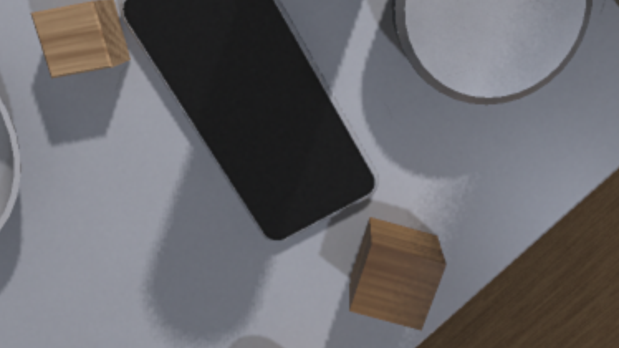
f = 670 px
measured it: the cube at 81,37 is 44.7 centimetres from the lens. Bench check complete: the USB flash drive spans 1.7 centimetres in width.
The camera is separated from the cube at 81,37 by 44.7 centimetres.
